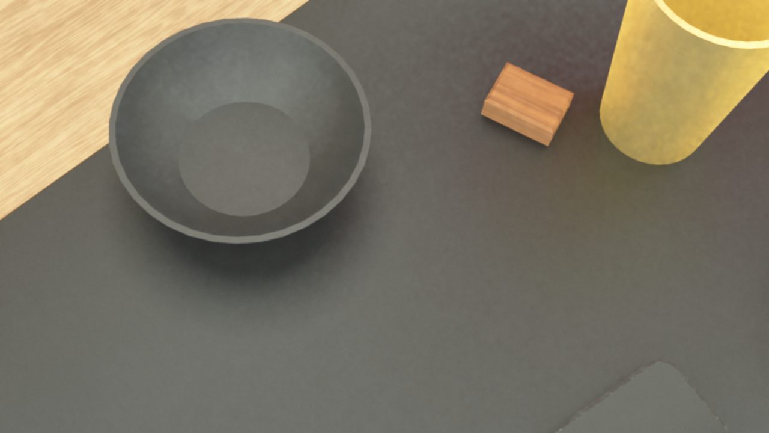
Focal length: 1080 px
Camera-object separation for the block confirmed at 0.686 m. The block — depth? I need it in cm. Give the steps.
Distance from the camera ≈ 68.6 cm (from the question)
There's nothing to calculate: the depth is 68.6 cm.
